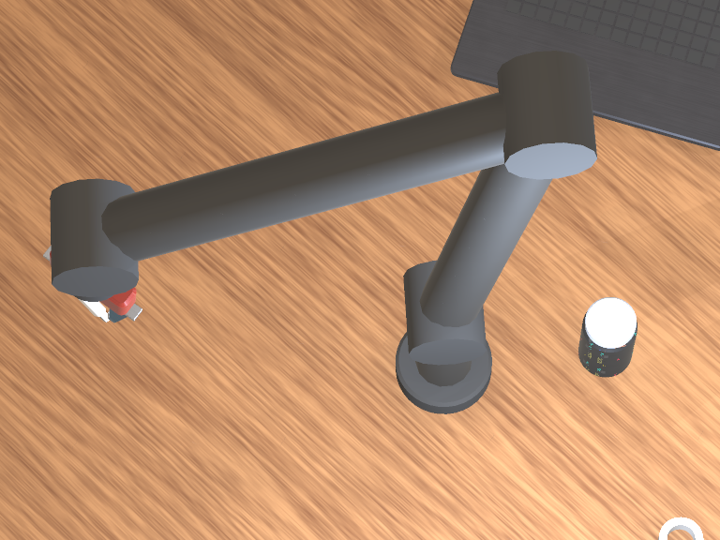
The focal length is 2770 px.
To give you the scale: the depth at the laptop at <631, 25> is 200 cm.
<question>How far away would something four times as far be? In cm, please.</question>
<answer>800 cm</answer>
